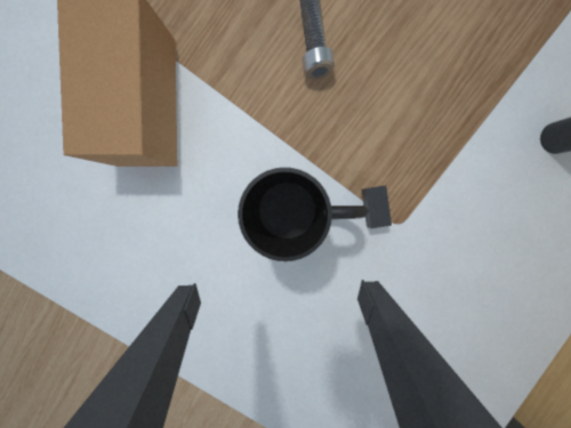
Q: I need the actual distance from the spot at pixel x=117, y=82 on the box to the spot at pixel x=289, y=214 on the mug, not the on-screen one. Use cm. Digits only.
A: 18.8
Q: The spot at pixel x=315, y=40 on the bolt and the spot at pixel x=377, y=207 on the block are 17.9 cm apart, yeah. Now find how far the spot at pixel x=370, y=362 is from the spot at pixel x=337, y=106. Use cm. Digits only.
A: 29.6
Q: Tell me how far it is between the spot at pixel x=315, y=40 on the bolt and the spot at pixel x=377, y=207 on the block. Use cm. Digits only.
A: 17.9
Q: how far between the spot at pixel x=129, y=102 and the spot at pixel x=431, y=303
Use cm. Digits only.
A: 36.7
